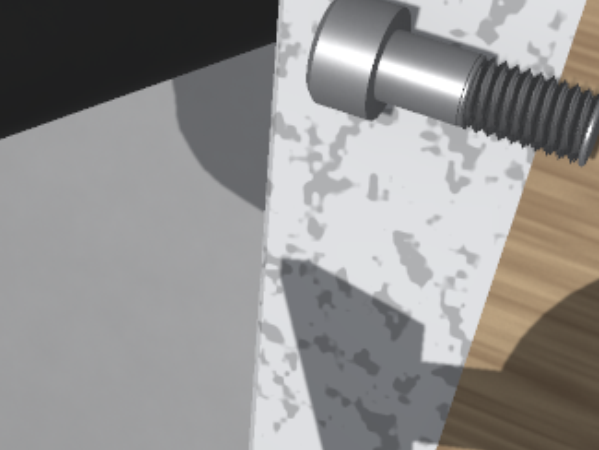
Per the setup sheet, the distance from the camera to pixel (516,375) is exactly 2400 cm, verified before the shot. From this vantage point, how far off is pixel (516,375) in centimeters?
Roughly 29.4 cm. The 2400 cm figure must have the wrong number or unit.
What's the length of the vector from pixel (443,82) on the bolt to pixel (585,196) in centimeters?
My estimate is 4.2 cm.
